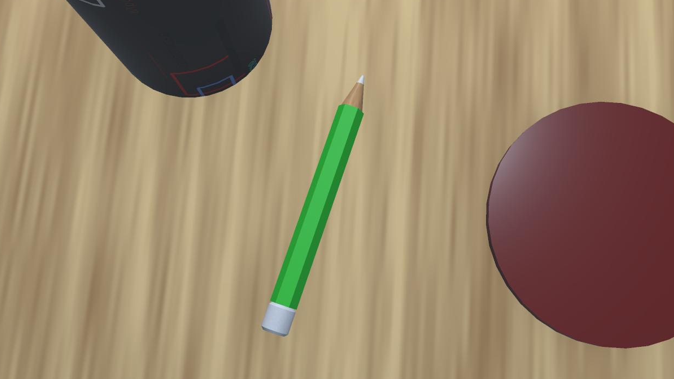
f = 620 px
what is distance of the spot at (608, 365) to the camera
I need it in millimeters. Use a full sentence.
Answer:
The z-distance from the camera to the spot at (608, 365) is 218 millimeters.
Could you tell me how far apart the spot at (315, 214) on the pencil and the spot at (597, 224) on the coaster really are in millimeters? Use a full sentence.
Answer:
The segment joining the spot at (315, 214) on the pencil and the spot at (597, 224) on the coaster has a length of 102 millimeters.
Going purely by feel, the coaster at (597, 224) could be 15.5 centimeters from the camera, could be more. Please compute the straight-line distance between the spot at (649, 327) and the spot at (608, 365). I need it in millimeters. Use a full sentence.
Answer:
In the real scene, the spot at (649, 327) and the spot at (608, 365) are separated by 19 millimeters, point to point.
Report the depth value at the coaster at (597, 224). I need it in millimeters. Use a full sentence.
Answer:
Seen from the camera, the coaster at (597, 224) lies at a depth of 223 millimeters.
